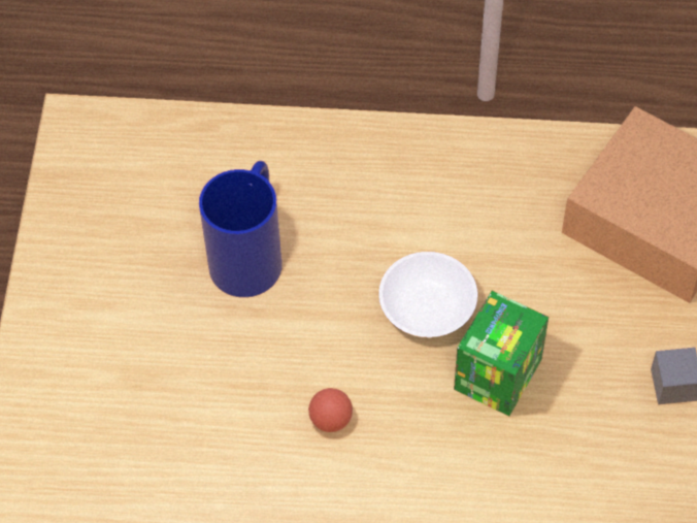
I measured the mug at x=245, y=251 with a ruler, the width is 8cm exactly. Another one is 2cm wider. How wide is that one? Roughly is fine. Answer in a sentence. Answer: That comes to 10cm.
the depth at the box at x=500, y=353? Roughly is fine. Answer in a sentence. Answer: That's 187cm.
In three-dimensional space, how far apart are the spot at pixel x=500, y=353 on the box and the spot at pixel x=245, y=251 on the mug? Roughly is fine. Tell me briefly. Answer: Straight line: 30cm.
